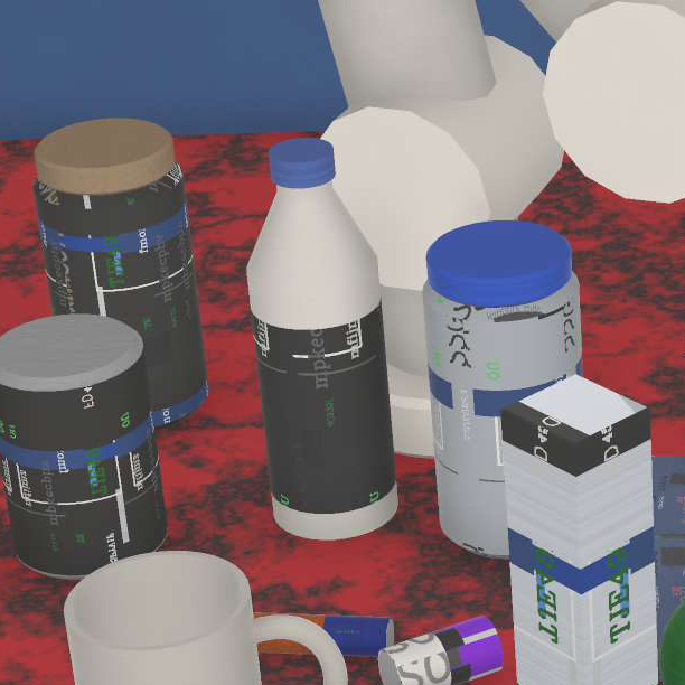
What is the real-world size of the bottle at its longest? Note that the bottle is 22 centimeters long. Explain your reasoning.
True size ~ 22.0 cm (your figure)
So the length is 22.0 cm.
